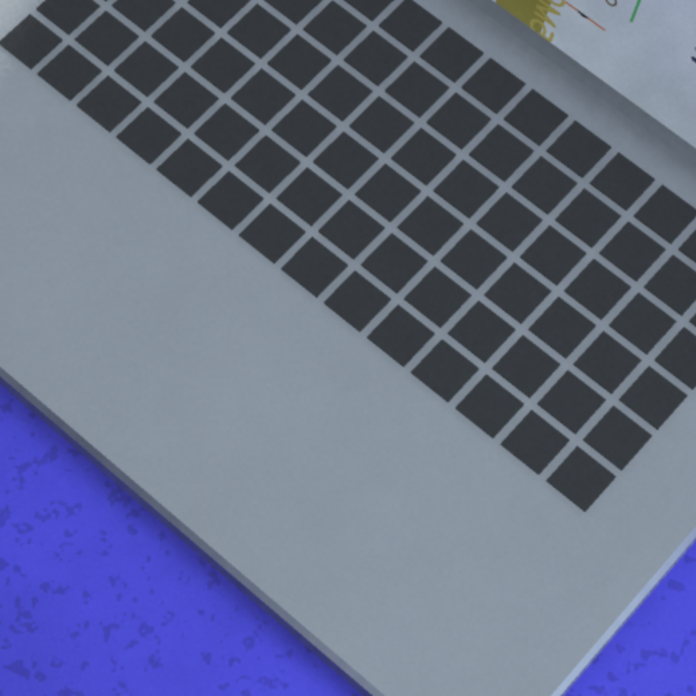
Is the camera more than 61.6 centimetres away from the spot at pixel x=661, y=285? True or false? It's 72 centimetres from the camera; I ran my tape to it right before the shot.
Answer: True
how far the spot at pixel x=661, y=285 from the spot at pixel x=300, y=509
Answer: 13.4 centimetres
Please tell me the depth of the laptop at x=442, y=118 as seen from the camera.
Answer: 74.2 centimetres
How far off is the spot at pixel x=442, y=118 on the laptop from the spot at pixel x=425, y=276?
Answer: 5.7 centimetres
